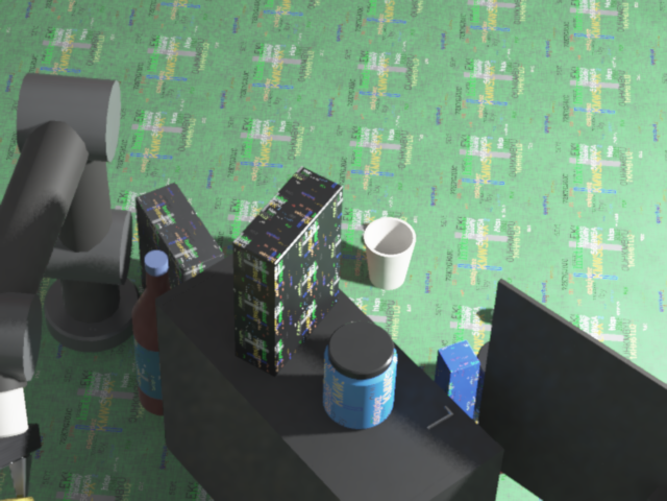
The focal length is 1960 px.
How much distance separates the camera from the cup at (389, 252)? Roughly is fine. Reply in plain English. It's roughly 2.9m from the lens.
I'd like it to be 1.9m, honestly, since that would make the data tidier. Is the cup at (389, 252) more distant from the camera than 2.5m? yep
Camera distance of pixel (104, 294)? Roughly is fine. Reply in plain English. I'd say 2.8m.
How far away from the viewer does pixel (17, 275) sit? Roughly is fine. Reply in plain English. It's roughly 2.4m from the lens.
